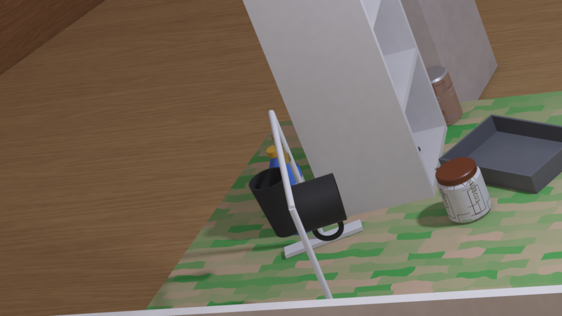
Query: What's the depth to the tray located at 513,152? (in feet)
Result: 14.1
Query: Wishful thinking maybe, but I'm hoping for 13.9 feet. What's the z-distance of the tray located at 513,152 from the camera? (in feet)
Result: 14.1
